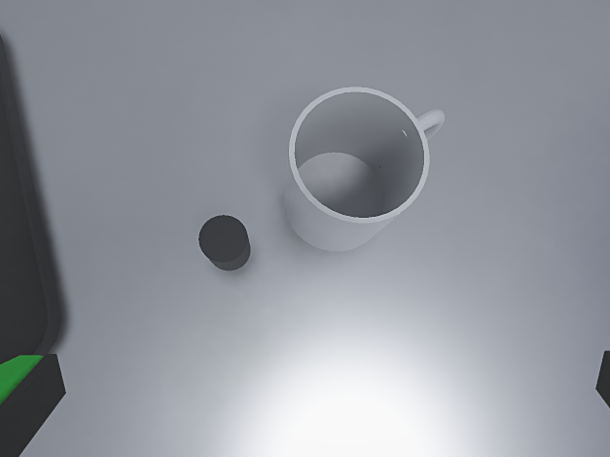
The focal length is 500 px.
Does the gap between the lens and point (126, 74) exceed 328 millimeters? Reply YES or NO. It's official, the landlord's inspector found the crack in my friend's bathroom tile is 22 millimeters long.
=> YES
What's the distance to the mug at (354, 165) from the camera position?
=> 386 millimeters
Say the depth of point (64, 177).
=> 374 millimeters
